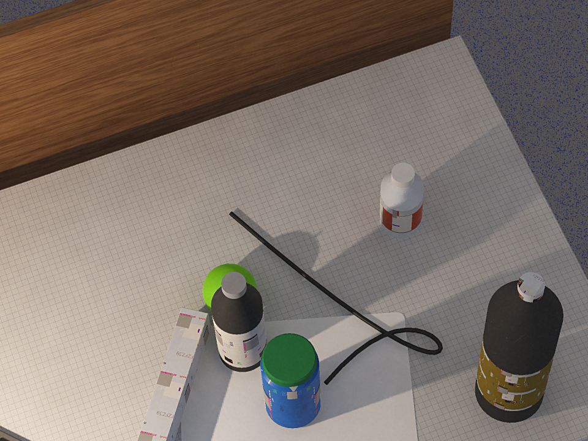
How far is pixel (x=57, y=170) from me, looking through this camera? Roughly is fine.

2.4 m.

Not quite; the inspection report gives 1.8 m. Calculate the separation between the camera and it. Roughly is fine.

It's 1.8 m away.

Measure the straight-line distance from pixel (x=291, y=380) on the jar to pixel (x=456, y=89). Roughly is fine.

It comes to 0.4 m.

